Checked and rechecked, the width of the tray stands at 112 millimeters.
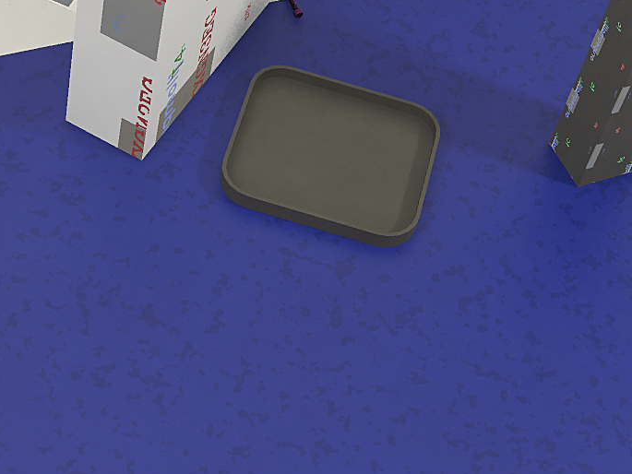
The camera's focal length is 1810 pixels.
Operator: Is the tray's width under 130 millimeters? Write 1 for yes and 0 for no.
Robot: 1
